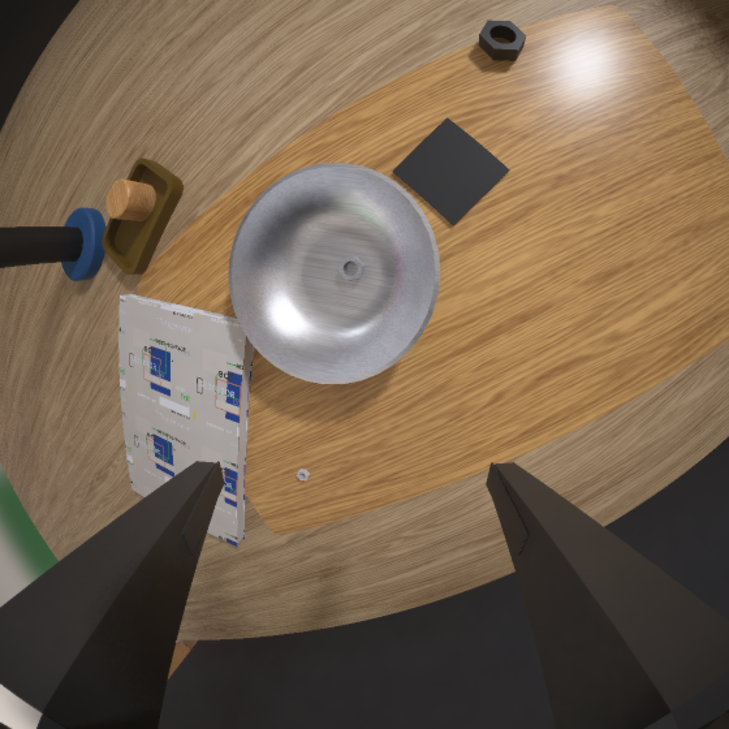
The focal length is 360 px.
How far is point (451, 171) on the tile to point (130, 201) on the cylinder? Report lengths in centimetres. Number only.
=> 27.9
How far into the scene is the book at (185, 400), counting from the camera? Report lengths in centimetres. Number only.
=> 31
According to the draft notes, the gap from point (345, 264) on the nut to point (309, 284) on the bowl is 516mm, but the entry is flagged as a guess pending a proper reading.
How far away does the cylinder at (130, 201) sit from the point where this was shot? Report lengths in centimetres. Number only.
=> 25.5
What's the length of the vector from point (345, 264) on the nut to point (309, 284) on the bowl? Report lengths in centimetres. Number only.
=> 3.5
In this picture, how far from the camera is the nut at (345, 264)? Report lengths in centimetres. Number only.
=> 25.2
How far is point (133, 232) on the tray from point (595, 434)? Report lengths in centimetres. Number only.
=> 47.4
